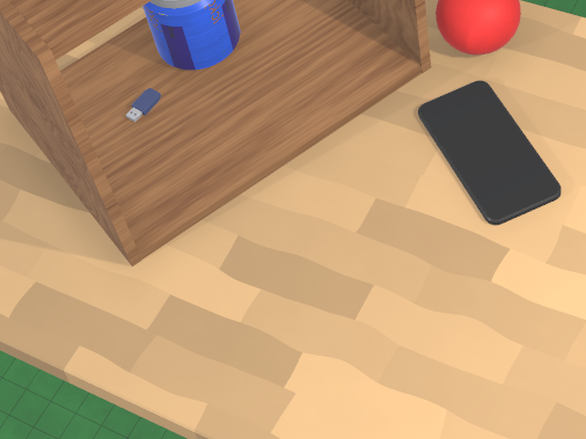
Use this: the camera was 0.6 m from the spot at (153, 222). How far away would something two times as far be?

1.2 m

